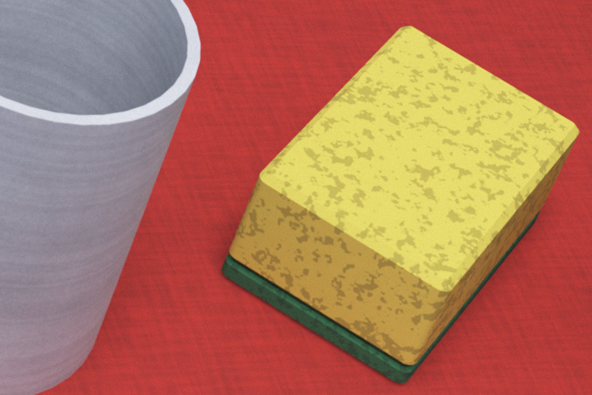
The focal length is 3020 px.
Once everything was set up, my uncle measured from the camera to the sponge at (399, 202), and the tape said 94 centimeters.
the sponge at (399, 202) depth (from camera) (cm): 94
